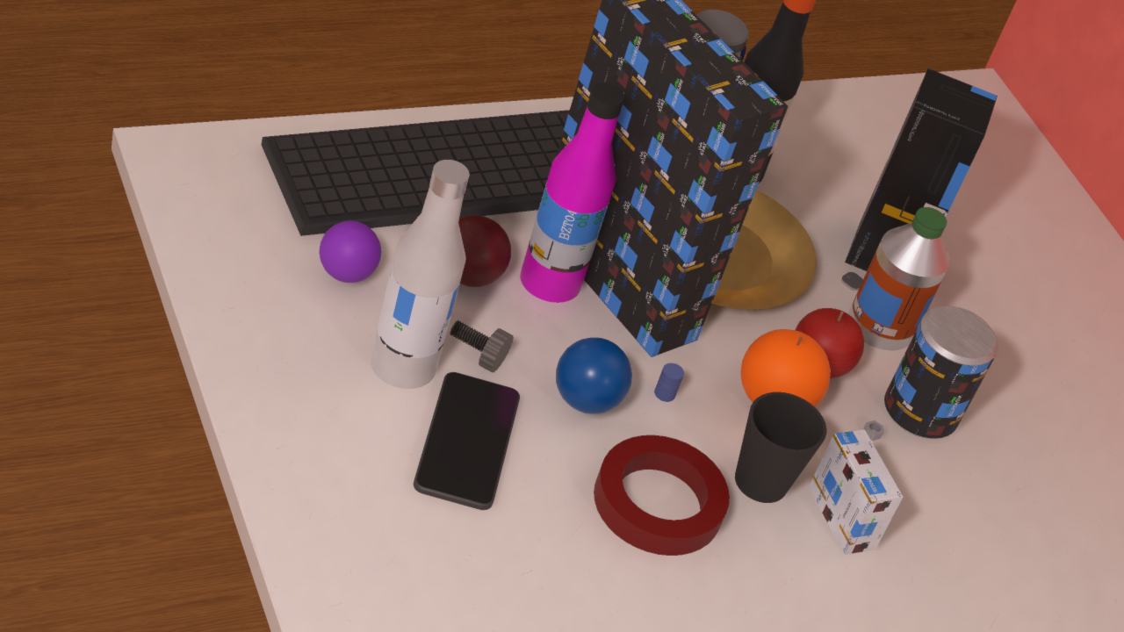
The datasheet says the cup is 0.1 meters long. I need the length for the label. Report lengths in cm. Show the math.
Actual size ≈ 10.0 cm (from the question)
So the length is 10.0 cm.
